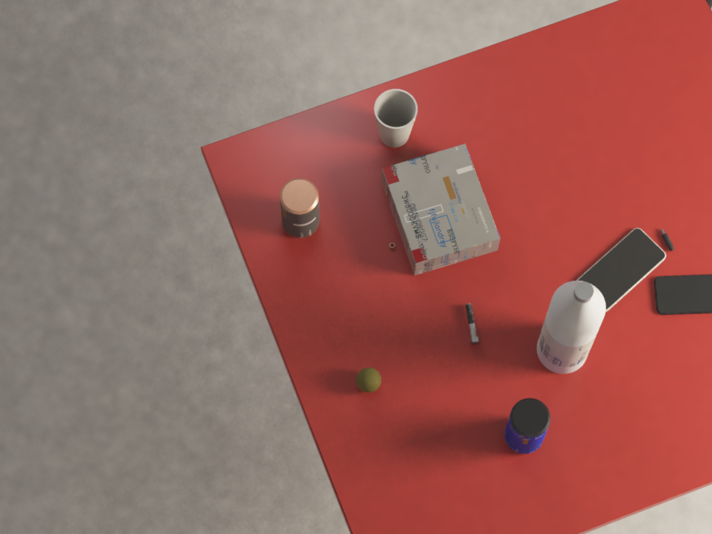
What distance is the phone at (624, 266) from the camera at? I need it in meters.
3.27 m
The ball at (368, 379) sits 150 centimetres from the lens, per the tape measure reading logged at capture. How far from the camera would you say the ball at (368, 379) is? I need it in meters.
1.5 m
